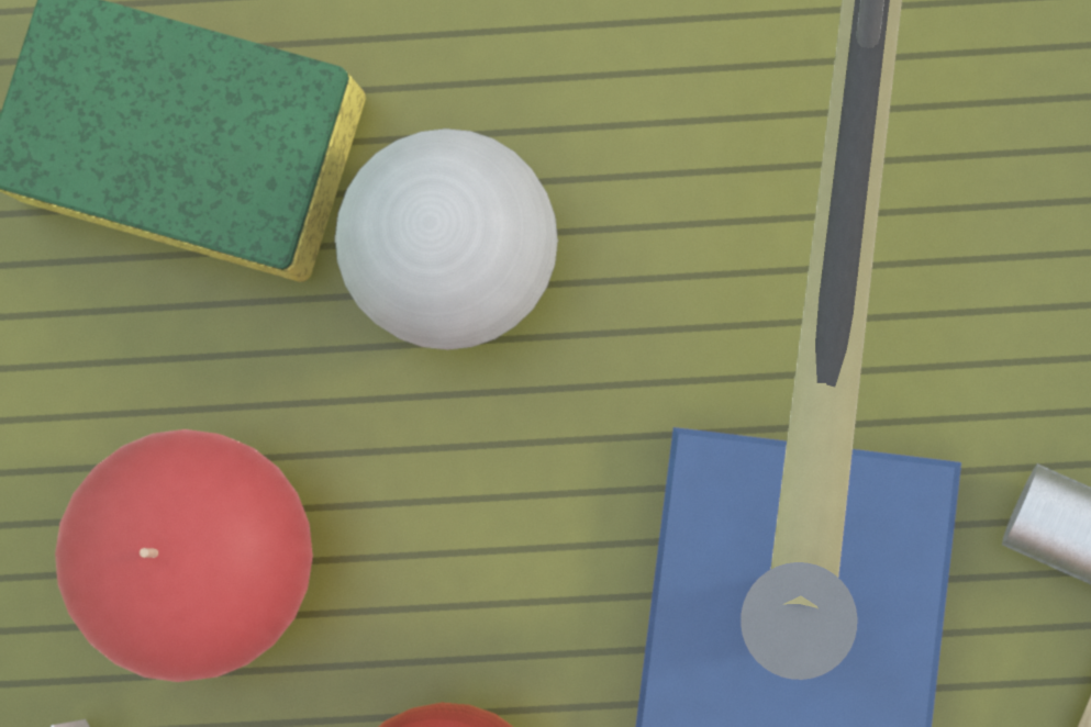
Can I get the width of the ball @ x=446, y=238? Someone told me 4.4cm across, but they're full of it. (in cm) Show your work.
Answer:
Distance from the camera ≈ 69.8 cm
Edge pixels: (368, 161), (524, 317)
Size in pixels = √((524 − 368)² + (317 − 161)²) = 221 px
Focal length ≈ 2350 px
True size = distance from the camera × size in pixels / focal length = 69.8 × 221 / 2350 = 6.6 cm
